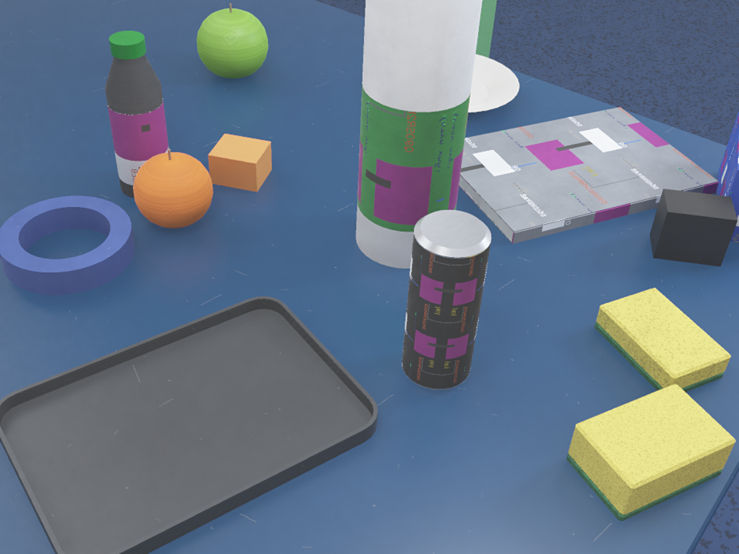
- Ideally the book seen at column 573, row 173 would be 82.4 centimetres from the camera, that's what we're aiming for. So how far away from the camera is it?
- 89.6 centimetres
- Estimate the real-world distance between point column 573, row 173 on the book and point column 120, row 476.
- 53.3 centimetres
